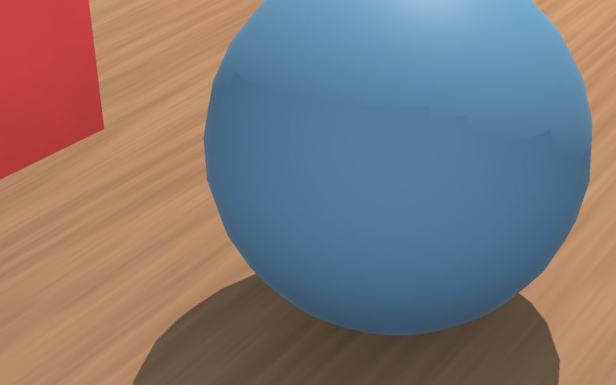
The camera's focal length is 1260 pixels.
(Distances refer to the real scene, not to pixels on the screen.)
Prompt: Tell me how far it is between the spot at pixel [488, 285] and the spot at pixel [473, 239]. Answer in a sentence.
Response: Measured in 3D, the distance from the spot at pixel [488, 285] to the spot at pixel [473, 239] is 1.3 cm.

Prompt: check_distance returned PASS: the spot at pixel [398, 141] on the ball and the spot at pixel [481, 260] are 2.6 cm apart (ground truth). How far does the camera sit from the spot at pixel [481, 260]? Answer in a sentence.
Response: The camera sees the spot at pixel [481, 260] at a depth of 21.1 cm.

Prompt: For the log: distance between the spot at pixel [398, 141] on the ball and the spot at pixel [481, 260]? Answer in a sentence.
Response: A straight line from the spot at pixel [398, 141] on the ball to the spot at pixel [481, 260] would be 2.6 cm long.

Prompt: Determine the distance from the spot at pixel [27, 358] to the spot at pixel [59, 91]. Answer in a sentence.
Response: From the spot at pixel [27, 358] to the spot at pixel [59, 91] it is 10 cm.

